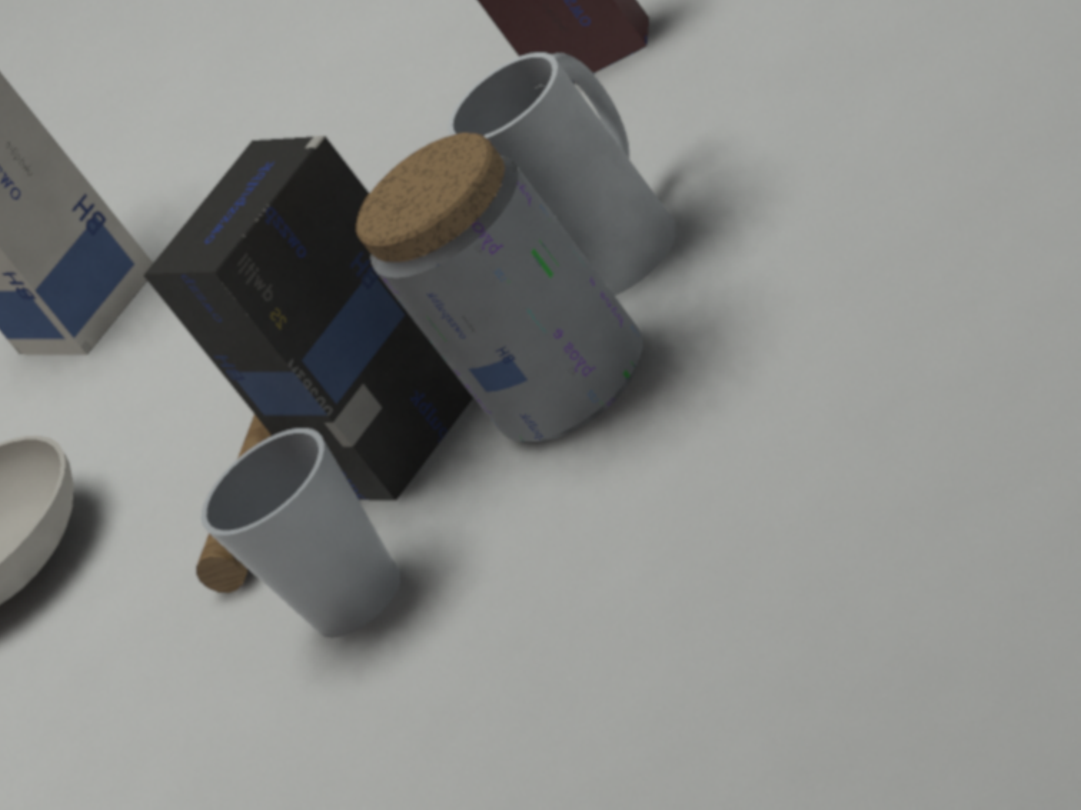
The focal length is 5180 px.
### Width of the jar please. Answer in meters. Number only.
0.08

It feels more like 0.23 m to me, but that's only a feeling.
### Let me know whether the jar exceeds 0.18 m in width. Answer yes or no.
No.

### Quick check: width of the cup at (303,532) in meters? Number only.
0.06

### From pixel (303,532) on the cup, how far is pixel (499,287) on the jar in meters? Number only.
0.15

